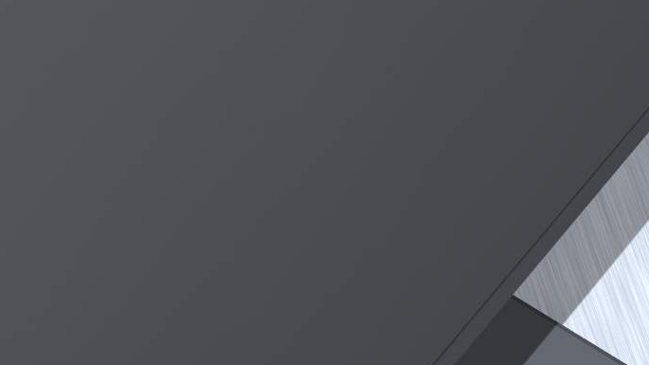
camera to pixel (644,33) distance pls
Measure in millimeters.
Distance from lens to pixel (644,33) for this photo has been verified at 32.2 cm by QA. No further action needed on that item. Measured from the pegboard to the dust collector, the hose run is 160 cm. 322
